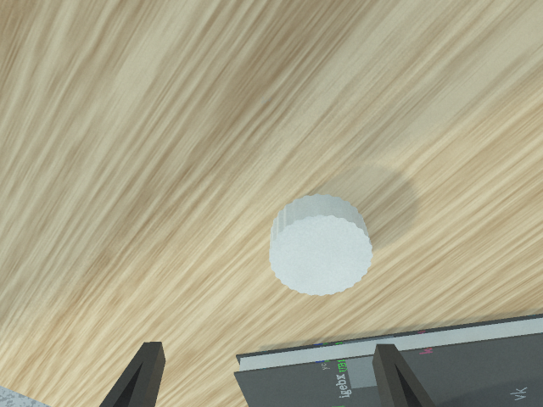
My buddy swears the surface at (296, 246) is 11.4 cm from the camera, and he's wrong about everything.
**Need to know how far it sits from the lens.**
It's 13.5 cm away.

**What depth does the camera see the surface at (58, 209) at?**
The camera is 14.7 cm from the surface at (58, 209).

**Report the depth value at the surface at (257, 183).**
13.8 cm, roughly.

